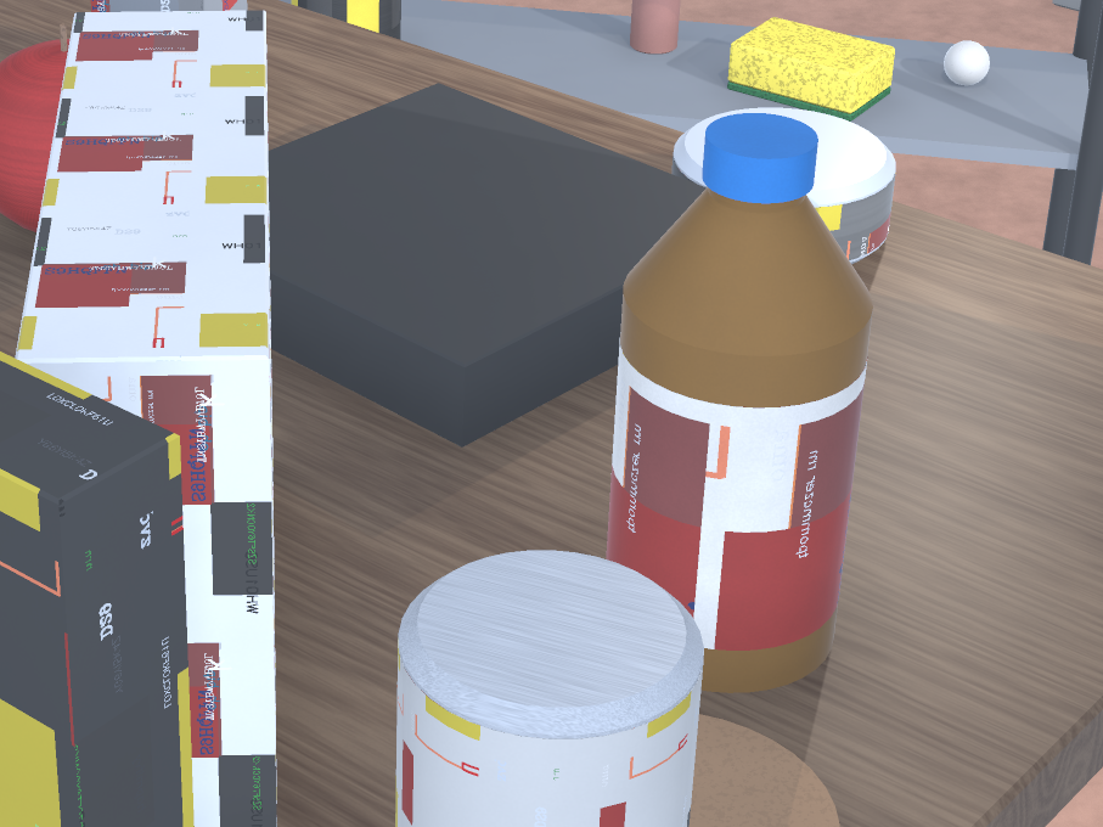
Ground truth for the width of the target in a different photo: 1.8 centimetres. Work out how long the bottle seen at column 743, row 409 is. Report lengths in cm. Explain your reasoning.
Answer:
Distance ≈ 69.4 cm
Endpoints: (720, 691), (760, 113)
Size in pixels = √((760 − 720)² + (691 − 113)²) = 579 px
Focal length ≈ 2480 px
Physical size = distance × size in pixels ÷ focal length = 69.4 × 579 ÷ 2480 = 16.2 cm
